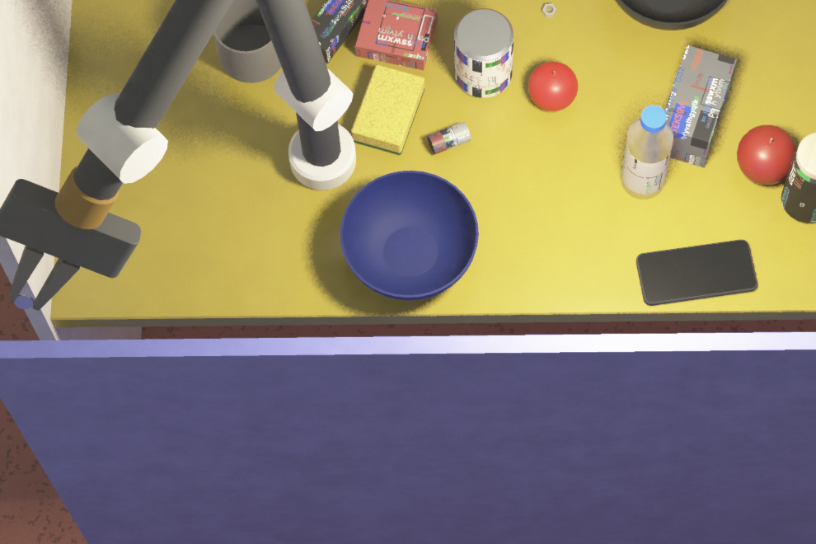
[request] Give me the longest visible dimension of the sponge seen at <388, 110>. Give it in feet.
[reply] ~0.4 feet
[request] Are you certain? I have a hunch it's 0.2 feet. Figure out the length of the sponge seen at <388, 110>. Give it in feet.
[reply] ~0.4 feet
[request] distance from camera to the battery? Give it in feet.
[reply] ~9 feet
